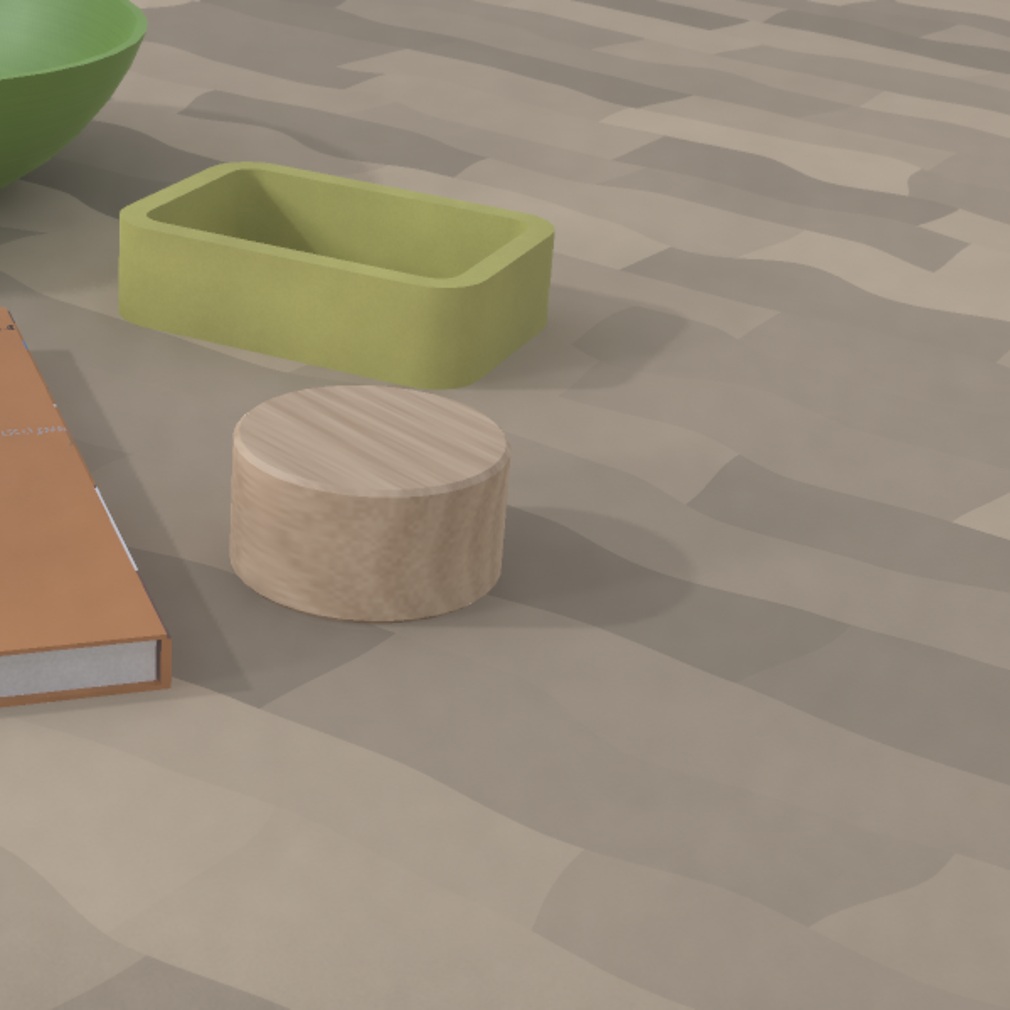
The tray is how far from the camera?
Around 0.568 m.
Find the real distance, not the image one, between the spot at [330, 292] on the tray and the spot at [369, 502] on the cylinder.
Around 0.141 m.
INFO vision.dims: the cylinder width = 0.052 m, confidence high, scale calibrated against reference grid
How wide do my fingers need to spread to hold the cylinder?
0.052 m.
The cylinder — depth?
Around 0.411 m.
